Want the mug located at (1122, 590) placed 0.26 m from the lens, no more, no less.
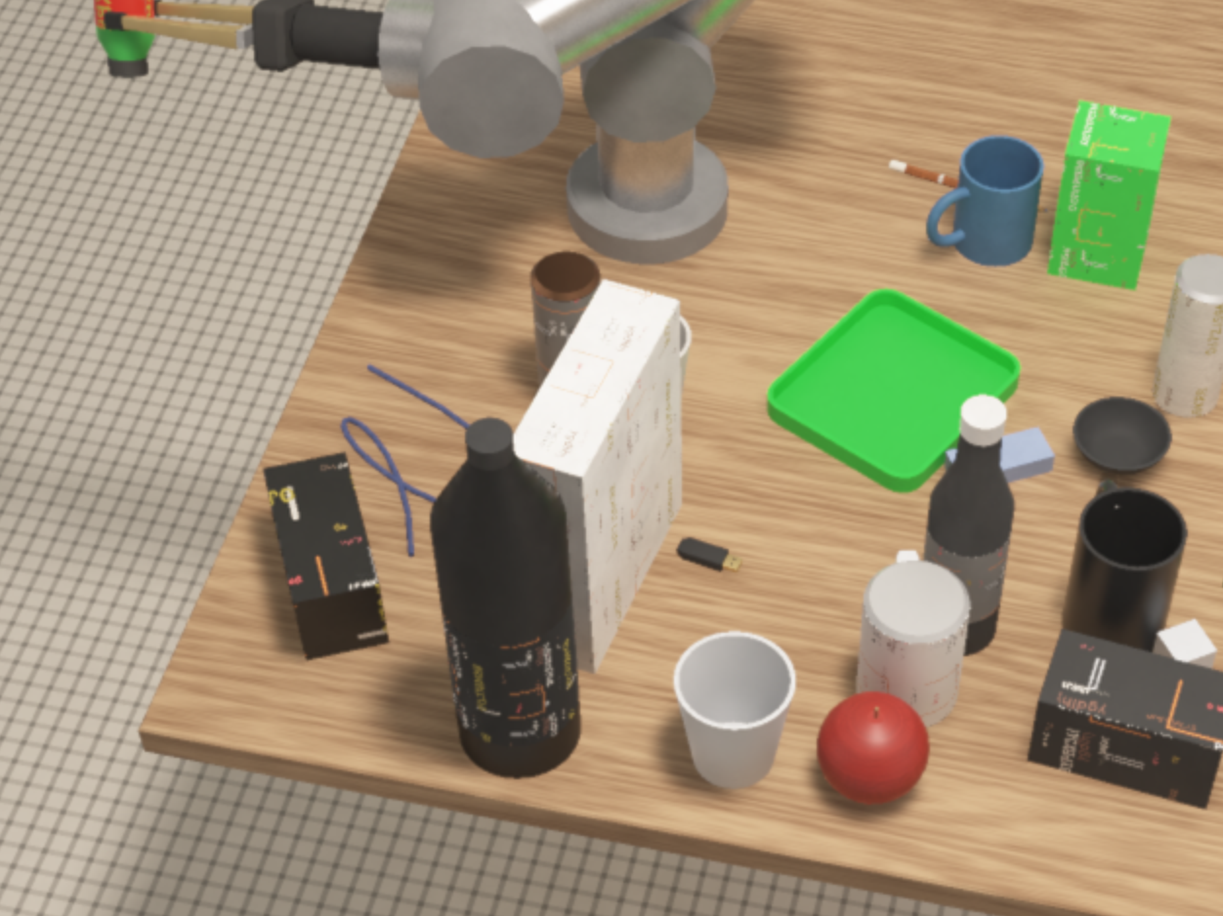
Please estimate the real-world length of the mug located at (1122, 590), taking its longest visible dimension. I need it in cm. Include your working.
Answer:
Depth ≈ 178.5 cm
Endpoints: (1106, 639), (1142, 489)
Size in the image = sqrt((1142 - 1106)^2 + (639 - 489)^2) = 154 px
Focal length ≈ 2470 px
Real size = depth * size in the image / focal length = 178.5 * 154 / 2470 = 11.1 cm
